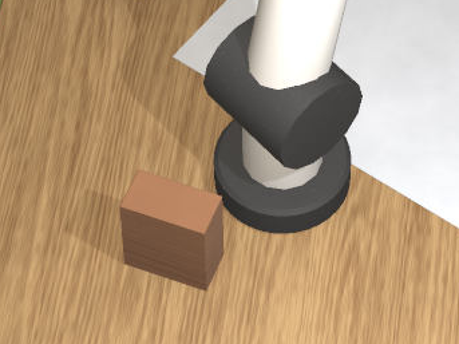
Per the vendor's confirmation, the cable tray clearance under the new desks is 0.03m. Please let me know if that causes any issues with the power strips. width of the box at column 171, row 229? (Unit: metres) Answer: The span of the box at column 171, row 229 from edge to edge is 0.1m.
